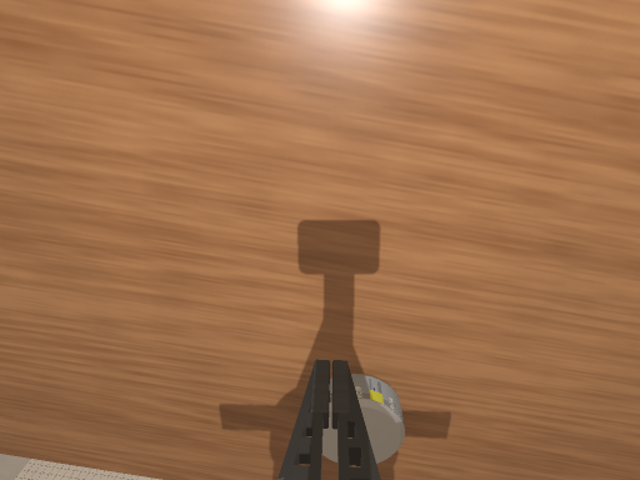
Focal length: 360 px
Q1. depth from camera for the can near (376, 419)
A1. 30cm

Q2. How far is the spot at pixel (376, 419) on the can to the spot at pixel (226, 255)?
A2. 18.5cm

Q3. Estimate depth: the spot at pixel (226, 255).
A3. 28.2cm

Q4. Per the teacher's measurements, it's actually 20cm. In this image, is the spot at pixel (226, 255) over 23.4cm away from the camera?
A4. no

